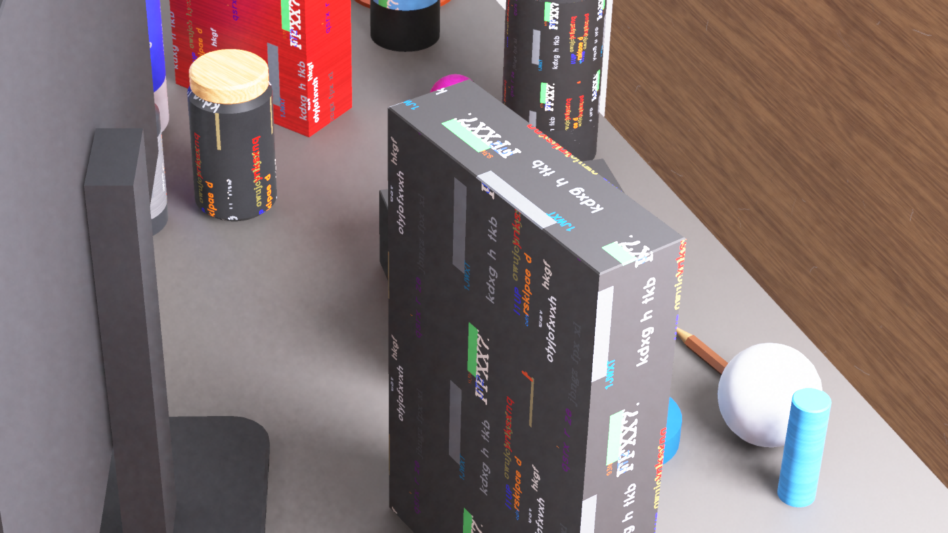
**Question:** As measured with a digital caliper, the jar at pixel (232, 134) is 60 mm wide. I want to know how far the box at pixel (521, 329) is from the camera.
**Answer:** 1012 mm

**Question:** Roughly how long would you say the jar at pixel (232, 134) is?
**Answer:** 126 mm

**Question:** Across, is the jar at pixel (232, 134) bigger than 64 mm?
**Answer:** no

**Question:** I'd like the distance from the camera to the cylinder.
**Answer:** 1201 mm

